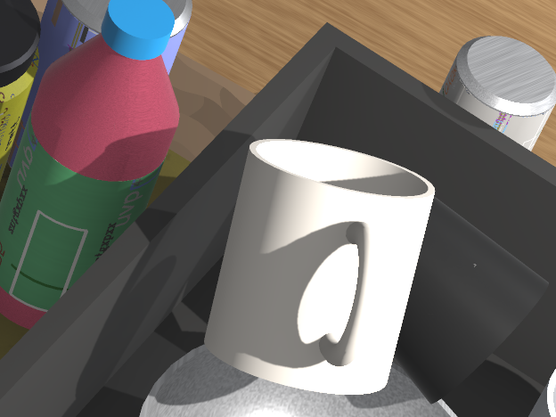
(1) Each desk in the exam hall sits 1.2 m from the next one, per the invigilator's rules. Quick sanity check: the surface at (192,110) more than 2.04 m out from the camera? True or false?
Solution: False
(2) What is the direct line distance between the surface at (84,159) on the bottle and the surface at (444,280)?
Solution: 0.17 m
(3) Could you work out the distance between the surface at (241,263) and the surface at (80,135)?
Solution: 0.1 m
